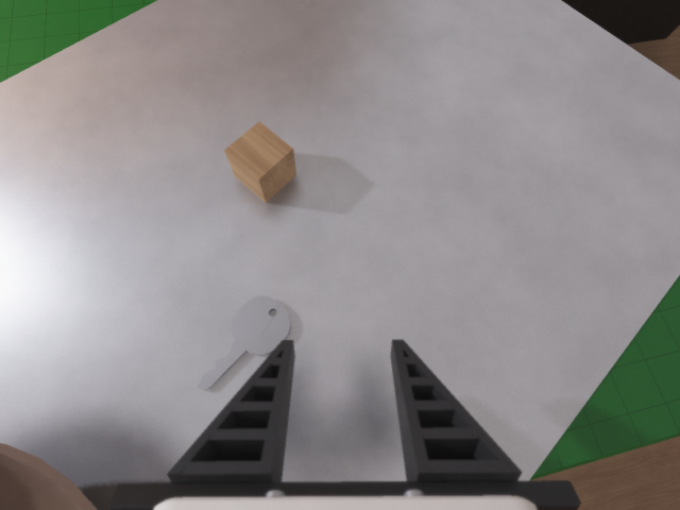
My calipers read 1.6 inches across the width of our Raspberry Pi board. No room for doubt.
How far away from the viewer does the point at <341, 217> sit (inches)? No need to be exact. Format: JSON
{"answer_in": 8}
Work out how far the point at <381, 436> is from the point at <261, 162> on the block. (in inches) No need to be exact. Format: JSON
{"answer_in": 6}
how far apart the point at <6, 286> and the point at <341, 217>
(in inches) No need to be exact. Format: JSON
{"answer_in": 7}
